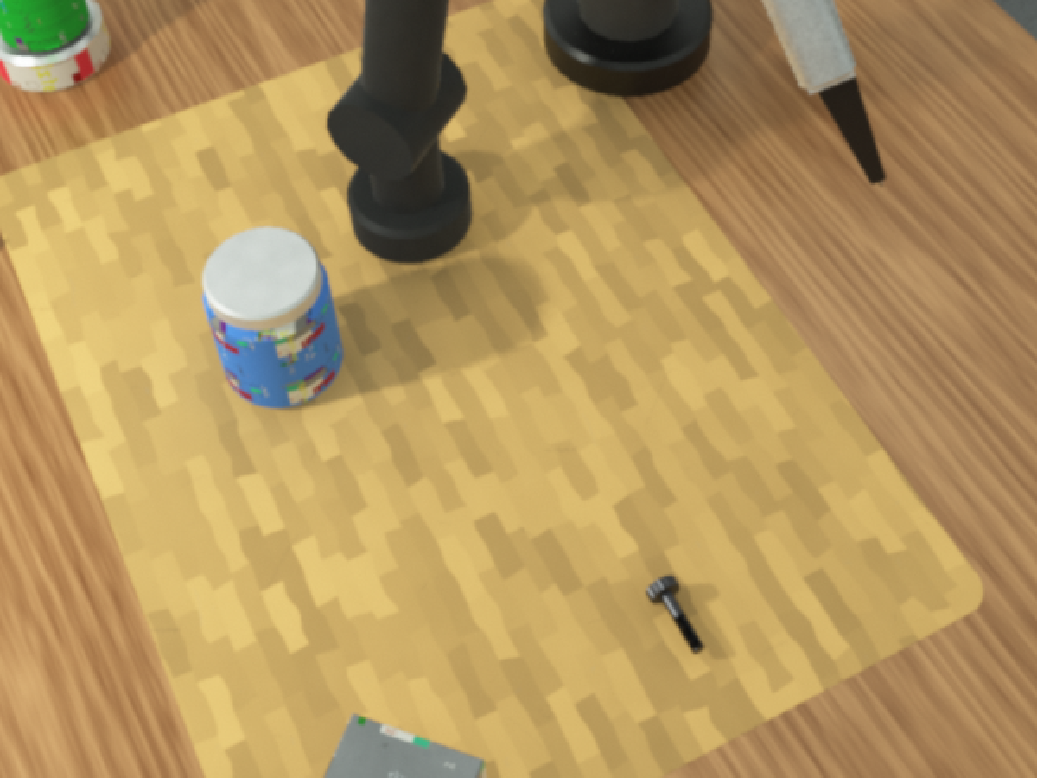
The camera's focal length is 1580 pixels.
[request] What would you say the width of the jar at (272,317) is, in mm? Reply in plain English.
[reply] Around 72 millimeters across.
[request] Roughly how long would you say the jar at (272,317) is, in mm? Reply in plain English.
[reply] It's 113 millimeters long.
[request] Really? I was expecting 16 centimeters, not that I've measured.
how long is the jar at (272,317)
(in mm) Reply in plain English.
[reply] around 113 millimeters
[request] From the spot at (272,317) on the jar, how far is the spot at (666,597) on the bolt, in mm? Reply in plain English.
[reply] 279 millimeters
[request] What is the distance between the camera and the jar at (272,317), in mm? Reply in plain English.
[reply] About 922 millimeters from the camera.
